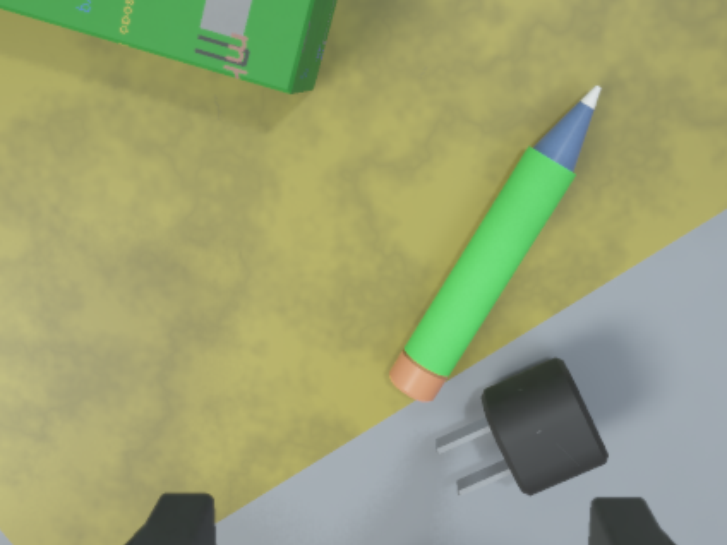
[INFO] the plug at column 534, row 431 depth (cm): 21
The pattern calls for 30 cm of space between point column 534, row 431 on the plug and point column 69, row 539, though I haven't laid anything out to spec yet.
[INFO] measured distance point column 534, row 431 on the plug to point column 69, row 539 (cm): 13
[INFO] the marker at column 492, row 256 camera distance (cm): 21
